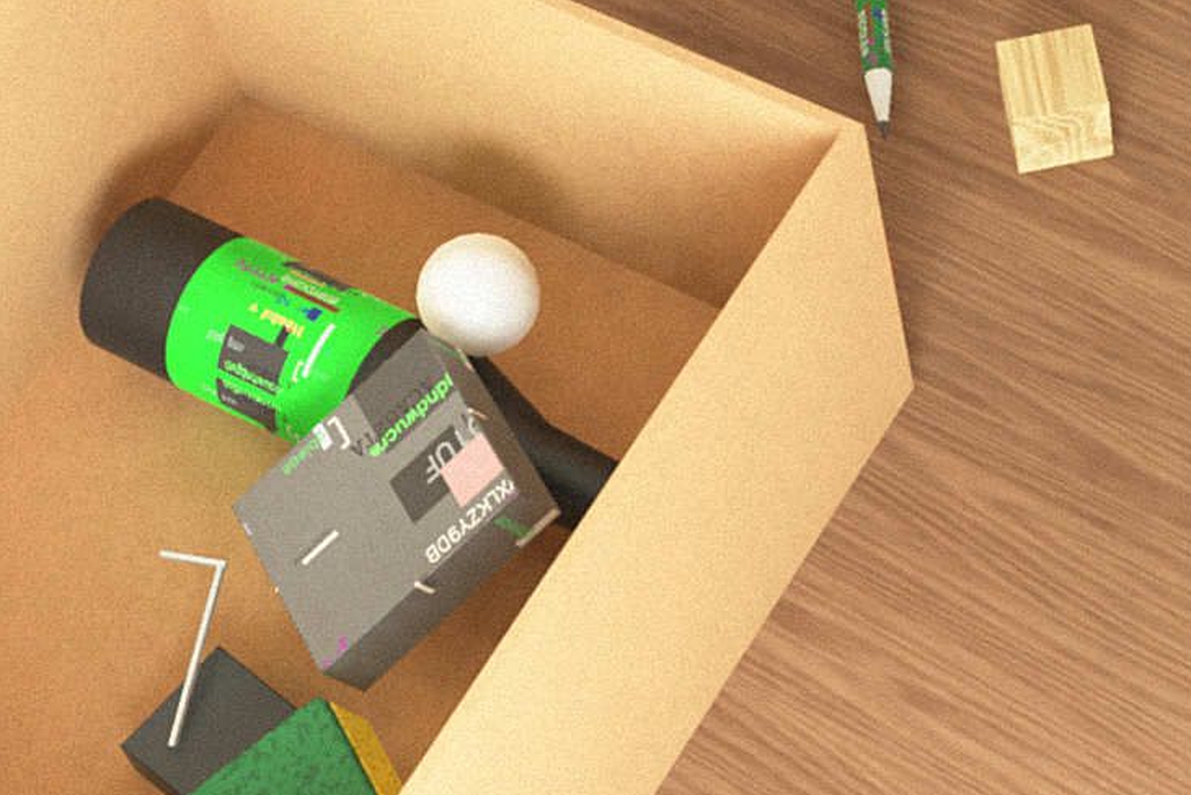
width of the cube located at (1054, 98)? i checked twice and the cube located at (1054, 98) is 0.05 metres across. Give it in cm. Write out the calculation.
Real size ≈ 5.0 cm, as given
Answer: 5.0 cm
